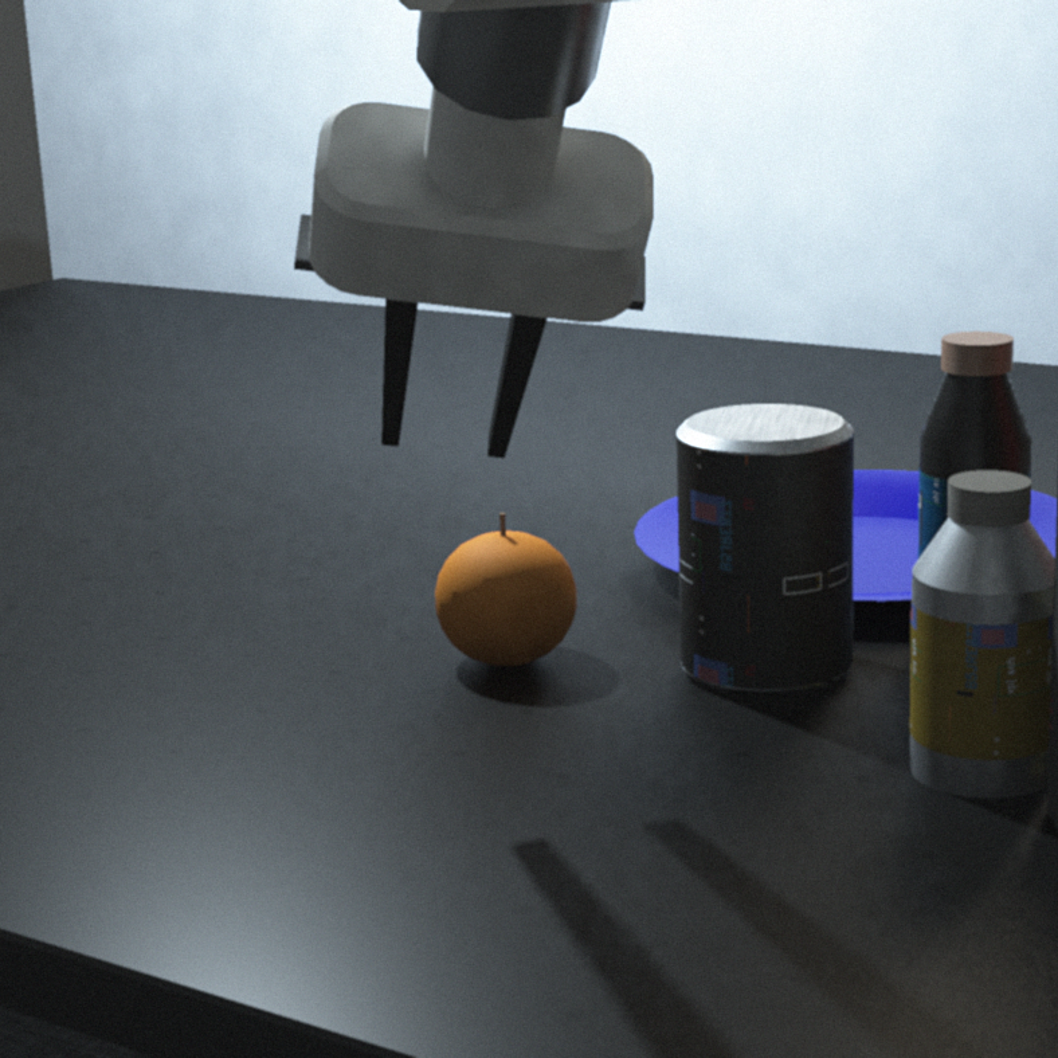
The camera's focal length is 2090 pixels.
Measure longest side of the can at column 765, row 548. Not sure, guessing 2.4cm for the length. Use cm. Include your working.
Depth ≈ 87.3 cm
Opposite edges: (765, 404), (765, 696)
Span in the image = 696 − 404 = 292 px
Actual span = depth × span in the image / focal length = 87.3 × 292 / 2090 = 12.2 cm
